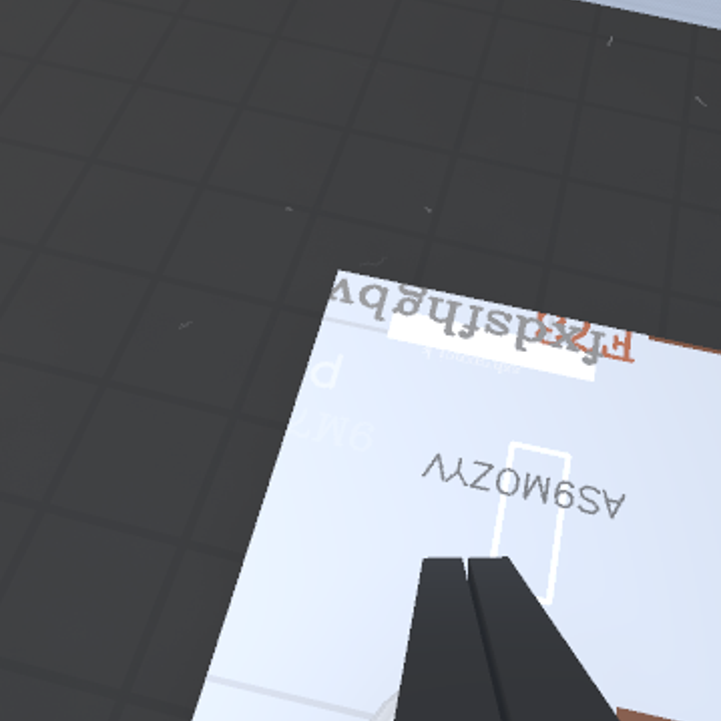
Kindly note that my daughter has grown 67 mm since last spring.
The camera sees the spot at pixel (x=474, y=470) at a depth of 205 mm.
